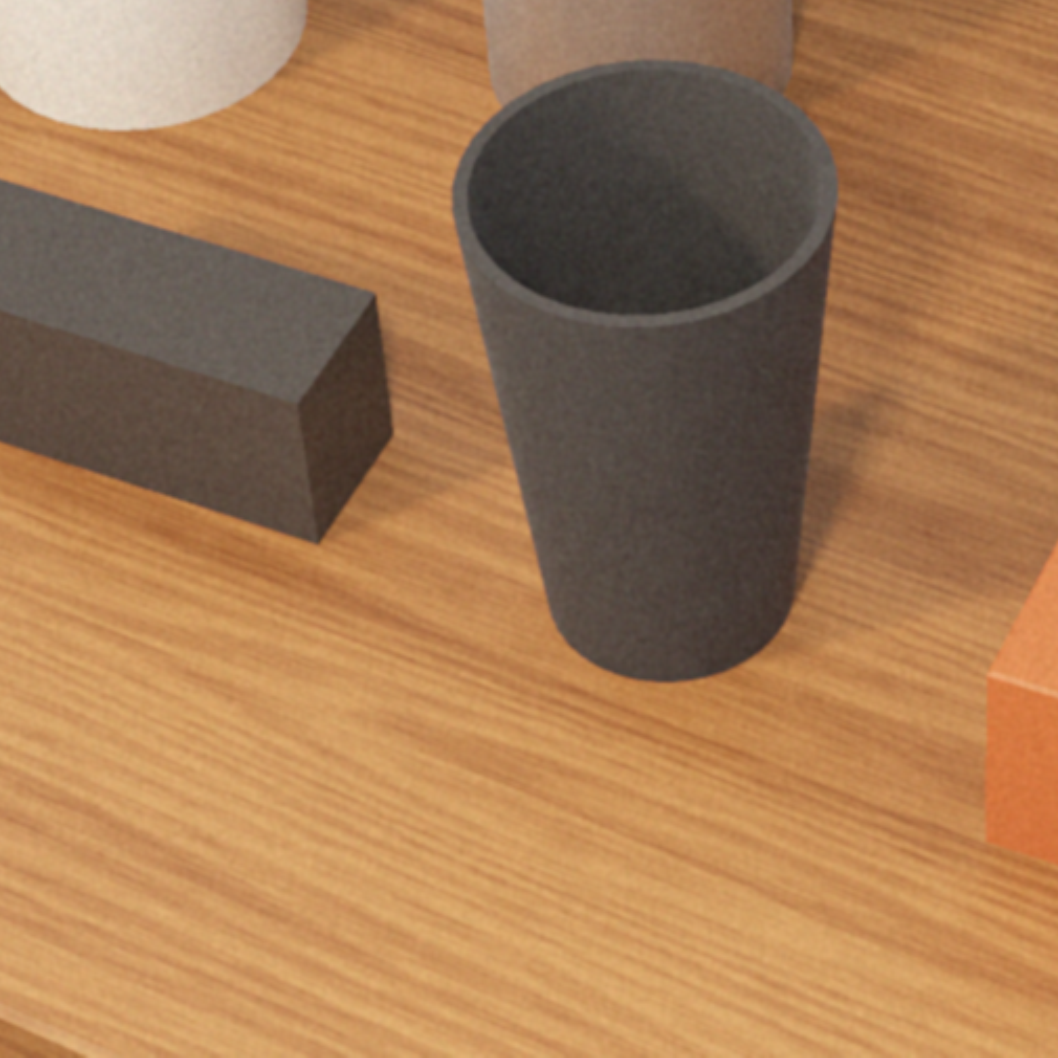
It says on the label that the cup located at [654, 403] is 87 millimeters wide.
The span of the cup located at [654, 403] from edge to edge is 87 millimeters.
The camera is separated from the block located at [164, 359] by 1300 millimeters.
